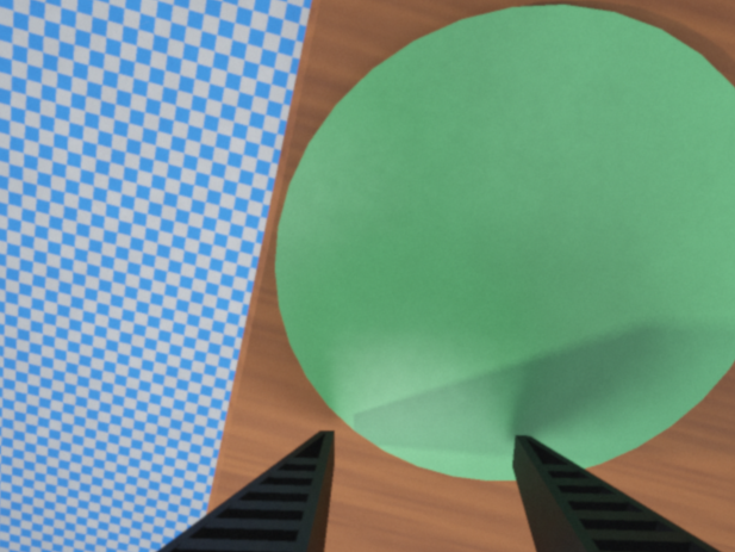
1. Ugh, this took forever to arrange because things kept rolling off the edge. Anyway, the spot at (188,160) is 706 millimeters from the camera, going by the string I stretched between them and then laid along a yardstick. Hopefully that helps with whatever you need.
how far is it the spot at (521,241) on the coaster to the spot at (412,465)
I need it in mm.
About 56 millimeters
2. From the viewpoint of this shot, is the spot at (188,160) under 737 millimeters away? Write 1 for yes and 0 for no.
1
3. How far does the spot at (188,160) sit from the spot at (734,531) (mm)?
About 718 millimeters
